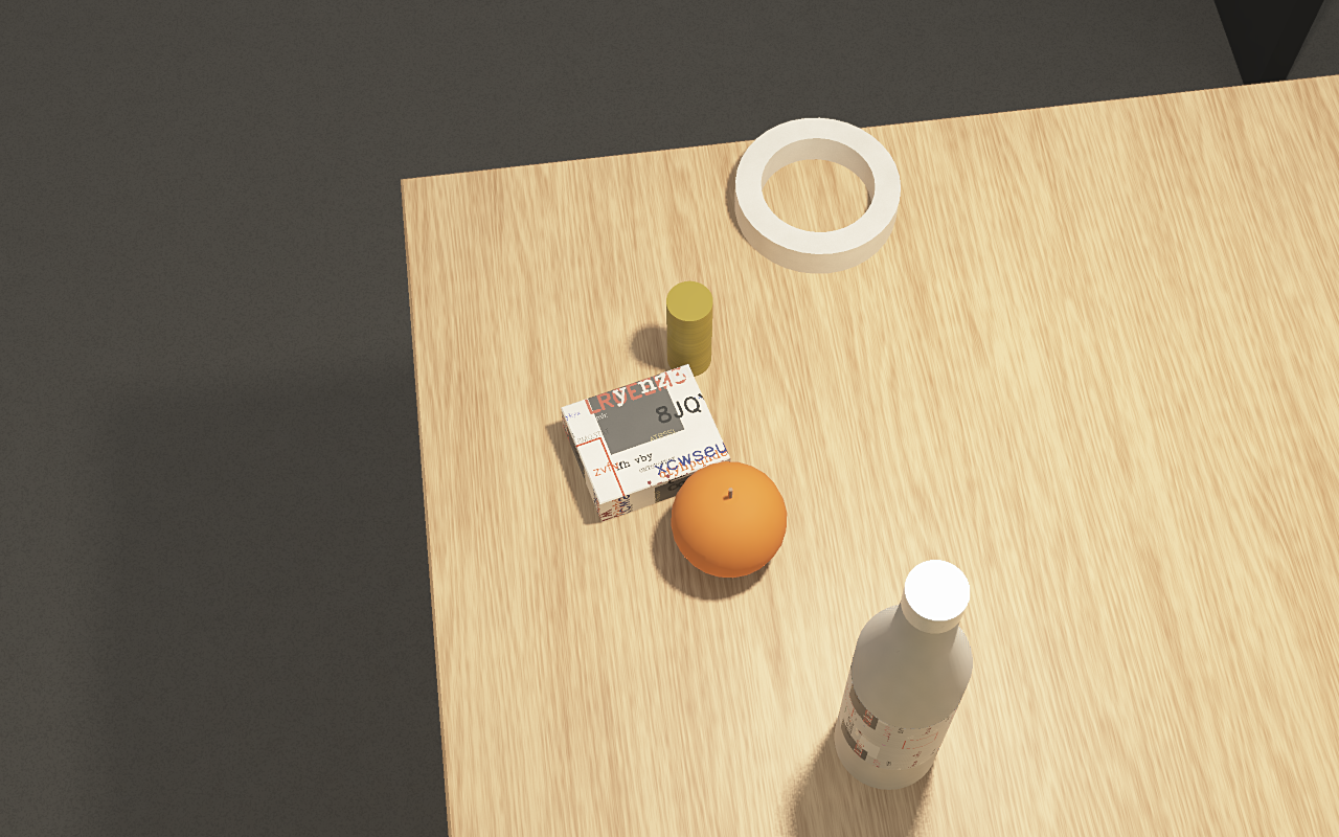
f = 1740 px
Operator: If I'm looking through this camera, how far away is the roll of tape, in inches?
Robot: 46.8 inches
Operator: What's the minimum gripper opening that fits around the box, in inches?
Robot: 3.4 inches
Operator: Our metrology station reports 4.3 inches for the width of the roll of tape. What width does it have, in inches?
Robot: 4.3 inches
